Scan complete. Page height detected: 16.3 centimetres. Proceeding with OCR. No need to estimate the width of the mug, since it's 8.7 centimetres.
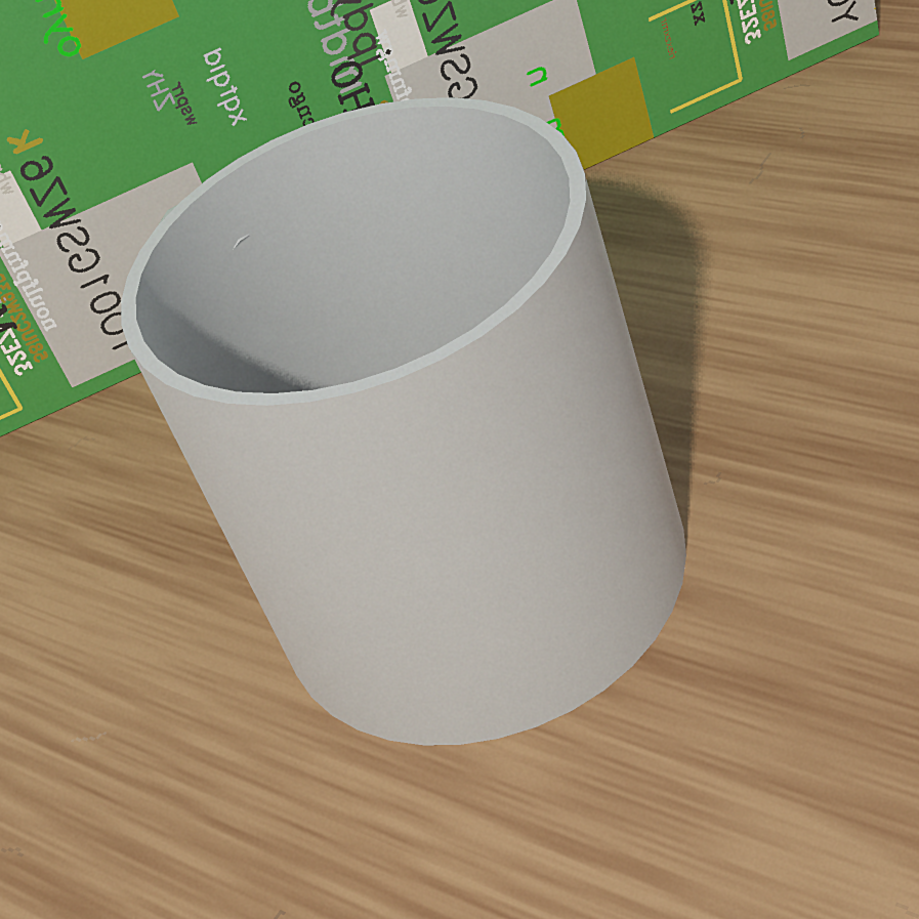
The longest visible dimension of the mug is 13.1 centimetres.
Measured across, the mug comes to 8.7 centimetres.
